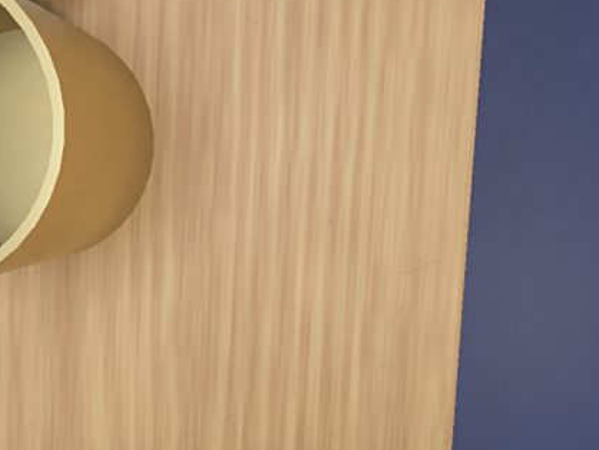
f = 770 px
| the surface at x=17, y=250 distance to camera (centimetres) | 20.8 |
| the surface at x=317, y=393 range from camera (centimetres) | 29.7 |
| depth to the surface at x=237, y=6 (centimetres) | 29.1 |
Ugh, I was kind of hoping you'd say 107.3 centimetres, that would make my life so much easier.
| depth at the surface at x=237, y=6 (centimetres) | 29.1 |
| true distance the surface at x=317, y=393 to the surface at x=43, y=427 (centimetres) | 11.2 |
